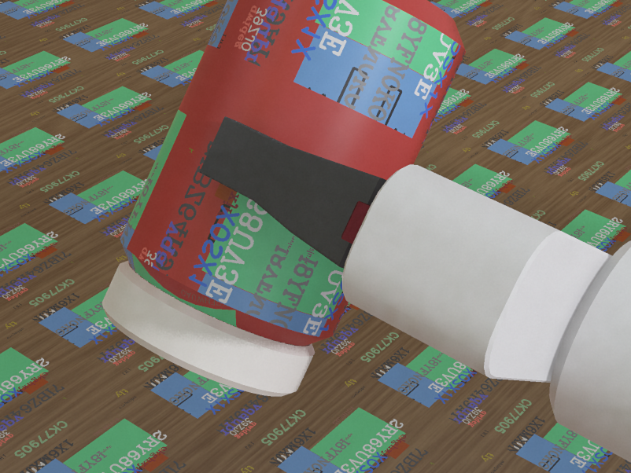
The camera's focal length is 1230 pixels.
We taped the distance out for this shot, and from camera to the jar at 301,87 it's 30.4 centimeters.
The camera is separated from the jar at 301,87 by 30.4 centimeters.
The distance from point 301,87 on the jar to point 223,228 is 4 centimeters.
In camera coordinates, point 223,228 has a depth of 30.8 centimeters.
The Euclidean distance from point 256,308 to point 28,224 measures 138.3 centimeters.
